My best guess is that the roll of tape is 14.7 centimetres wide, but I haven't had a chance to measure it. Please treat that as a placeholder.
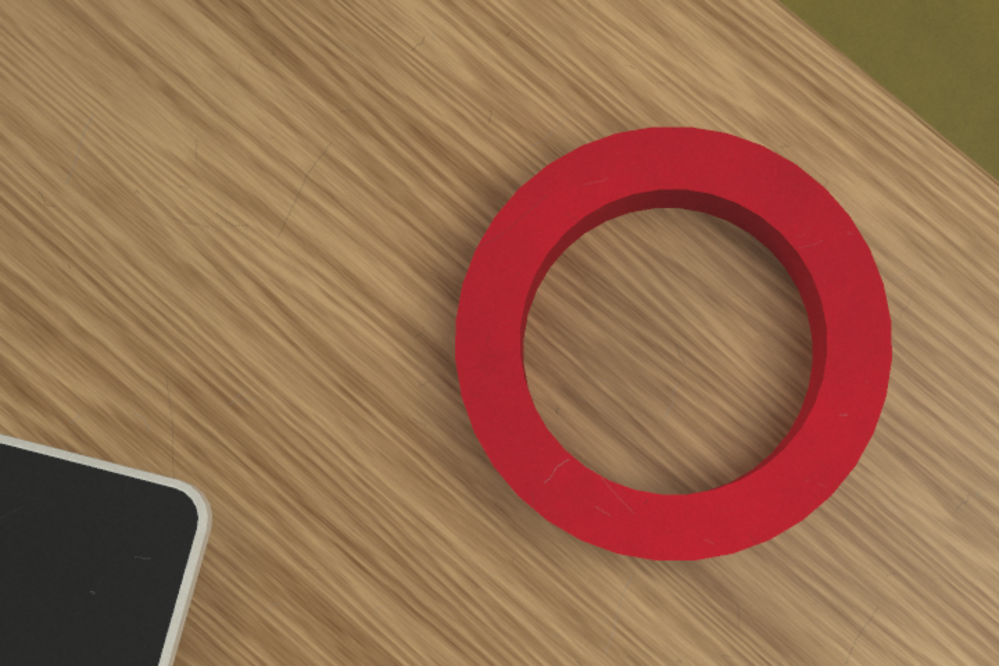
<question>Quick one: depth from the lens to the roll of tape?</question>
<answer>37.8 centimetres</answer>
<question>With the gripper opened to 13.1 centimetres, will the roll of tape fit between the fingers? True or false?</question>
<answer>true</answer>
